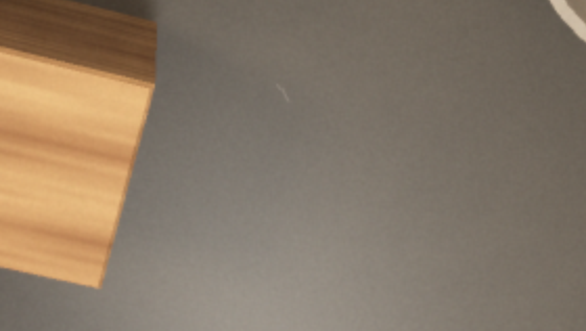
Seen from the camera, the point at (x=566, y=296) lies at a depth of 0.322m.
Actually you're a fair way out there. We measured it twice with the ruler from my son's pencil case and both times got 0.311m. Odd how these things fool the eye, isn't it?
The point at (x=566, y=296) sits 0.311m from the camera.
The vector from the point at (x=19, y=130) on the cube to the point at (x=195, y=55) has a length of 0.065m.
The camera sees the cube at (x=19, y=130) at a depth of 0.216m.
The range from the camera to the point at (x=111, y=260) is 0.29m.
